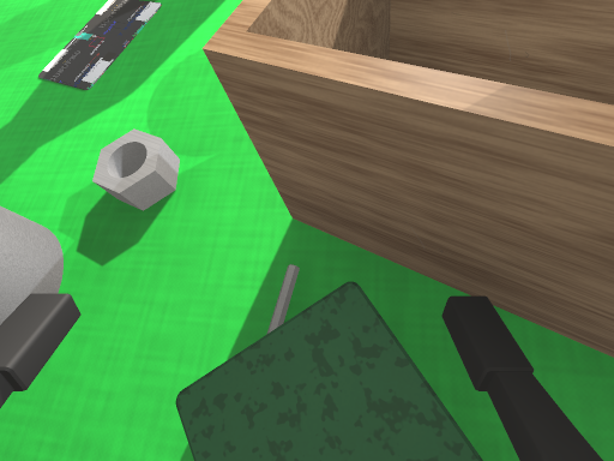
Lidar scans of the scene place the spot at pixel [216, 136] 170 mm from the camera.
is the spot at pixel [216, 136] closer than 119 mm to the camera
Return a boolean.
False
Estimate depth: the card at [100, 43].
227 mm.
